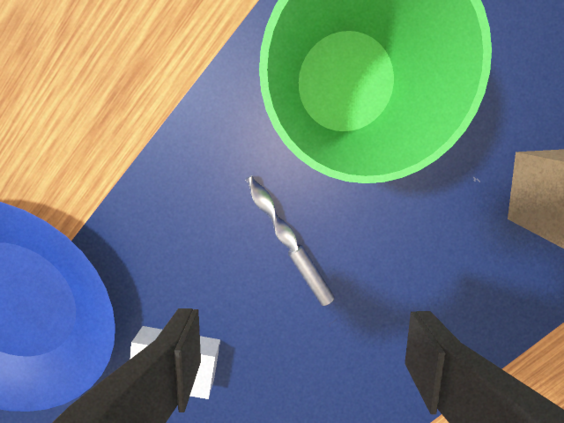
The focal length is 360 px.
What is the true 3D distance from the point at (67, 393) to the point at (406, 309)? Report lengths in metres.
About 0.247 metres
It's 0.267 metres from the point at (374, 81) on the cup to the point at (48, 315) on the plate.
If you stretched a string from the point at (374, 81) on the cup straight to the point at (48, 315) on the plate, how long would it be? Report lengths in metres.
0.267 metres
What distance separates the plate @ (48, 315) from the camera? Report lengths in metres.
About 0.254 metres
